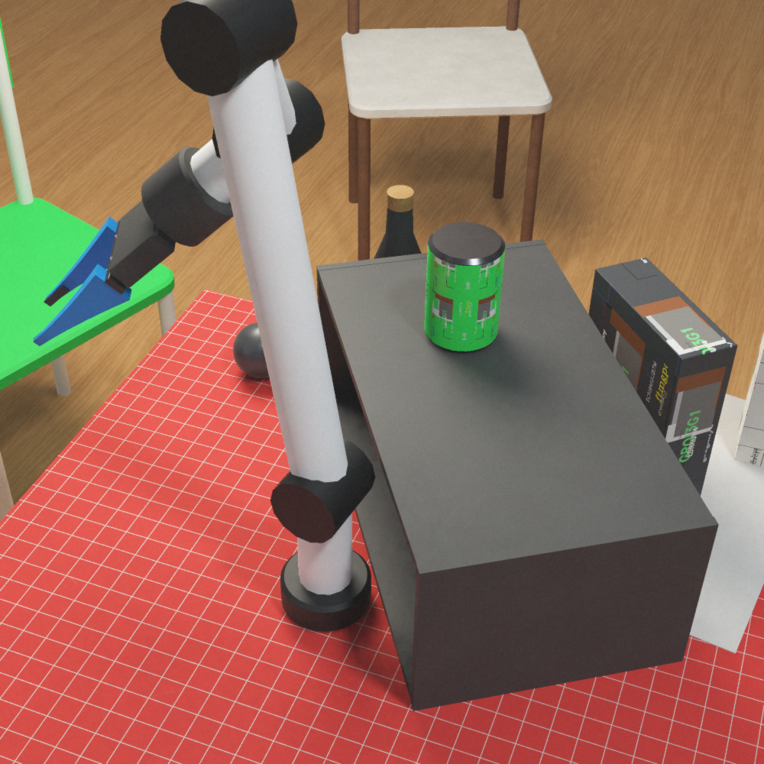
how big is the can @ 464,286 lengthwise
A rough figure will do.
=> Approximately 5 inches
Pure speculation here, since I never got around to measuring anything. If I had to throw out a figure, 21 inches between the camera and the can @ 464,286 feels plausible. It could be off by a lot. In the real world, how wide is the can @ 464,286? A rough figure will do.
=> Approximately 3 inches
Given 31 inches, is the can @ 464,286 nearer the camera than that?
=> No
